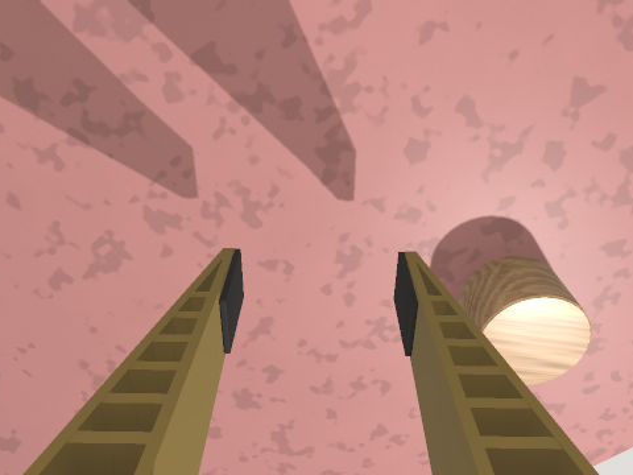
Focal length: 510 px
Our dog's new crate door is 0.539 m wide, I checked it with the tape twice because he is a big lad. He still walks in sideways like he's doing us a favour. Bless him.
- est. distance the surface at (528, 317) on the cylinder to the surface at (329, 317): 0.075 m
